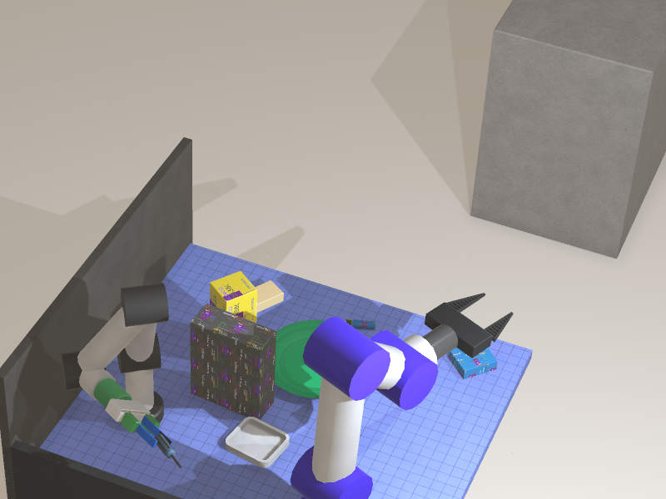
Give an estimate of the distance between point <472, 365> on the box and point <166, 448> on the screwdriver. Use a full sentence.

The vector from point <472, 365> on the box to point <166, 448> on the screwdriver has a length of 0.8 meters.

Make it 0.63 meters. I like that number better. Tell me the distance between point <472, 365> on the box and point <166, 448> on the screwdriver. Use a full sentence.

From point <472, 365> on the box to point <166, 448> on the screwdriver it is 0.8 meters.

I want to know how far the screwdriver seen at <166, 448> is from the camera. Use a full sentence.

The camera depth at the screwdriver seen at <166, 448> is 3.43 meters.

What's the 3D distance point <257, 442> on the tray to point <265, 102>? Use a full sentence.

The direct distance between point <257, 442> on the tray and point <265, 102> works out to 2.3 meters.

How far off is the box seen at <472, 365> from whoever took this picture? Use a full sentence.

The camera sees the box seen at <472, 365> at a depth of 3.94 meters.

